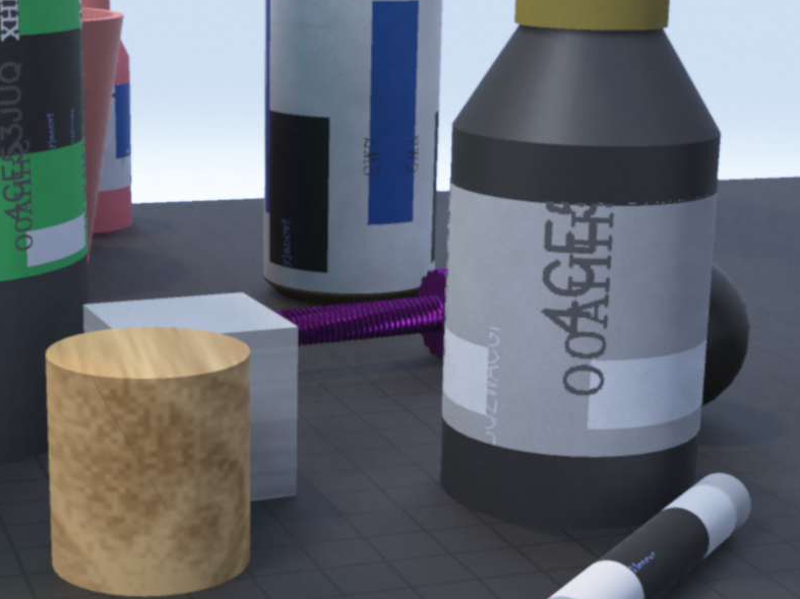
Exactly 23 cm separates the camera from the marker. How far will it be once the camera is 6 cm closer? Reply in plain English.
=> That would be 17 cm.
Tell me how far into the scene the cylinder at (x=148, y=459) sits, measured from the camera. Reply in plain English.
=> Along the camera's viewing axis, the cylinder at (x=148, y=459) is 24 cm out.
